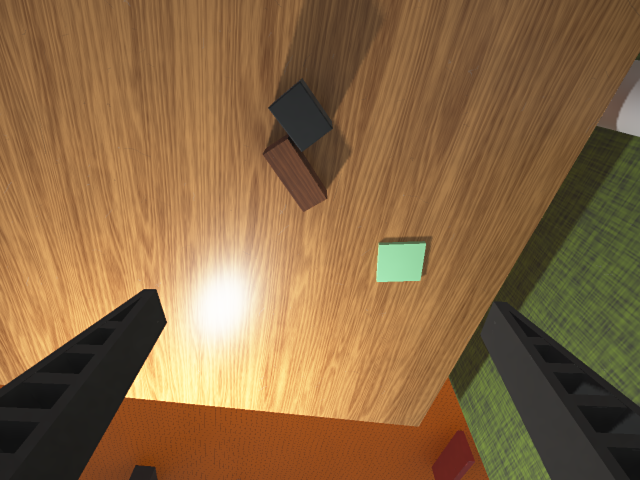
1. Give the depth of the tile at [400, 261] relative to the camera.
19.8 in.
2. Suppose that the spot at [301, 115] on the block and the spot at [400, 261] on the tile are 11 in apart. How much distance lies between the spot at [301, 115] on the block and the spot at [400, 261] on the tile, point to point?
11 in.
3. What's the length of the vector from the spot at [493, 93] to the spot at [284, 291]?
16.6 in.
